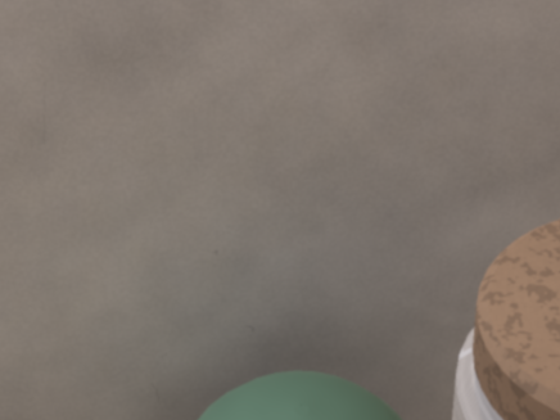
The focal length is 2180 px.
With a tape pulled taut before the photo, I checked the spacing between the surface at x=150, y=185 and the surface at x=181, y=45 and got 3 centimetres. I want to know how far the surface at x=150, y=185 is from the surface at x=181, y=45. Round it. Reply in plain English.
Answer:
It's 3 centimetres.
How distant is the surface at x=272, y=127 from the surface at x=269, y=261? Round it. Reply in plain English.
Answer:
Straight line: 3 centimetres.
